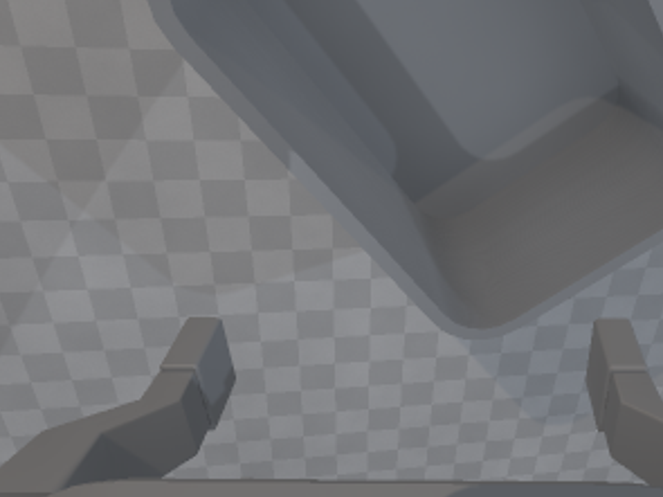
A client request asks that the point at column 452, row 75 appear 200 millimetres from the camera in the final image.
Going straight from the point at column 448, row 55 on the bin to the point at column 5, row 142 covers 163 millimetres.
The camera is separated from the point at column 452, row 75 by 233 millimetres.
